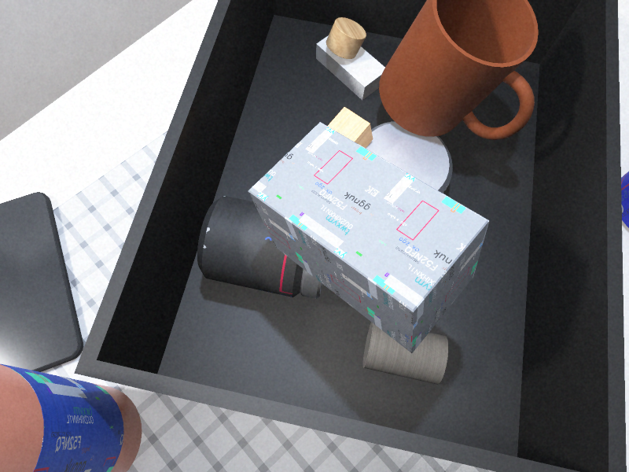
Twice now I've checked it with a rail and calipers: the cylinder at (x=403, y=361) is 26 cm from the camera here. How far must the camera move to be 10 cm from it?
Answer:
That would be 16 cm.
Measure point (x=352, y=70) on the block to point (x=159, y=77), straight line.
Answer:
Straight line: 14.2 cm.
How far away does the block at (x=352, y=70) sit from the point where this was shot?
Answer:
That's 34.2 cm.
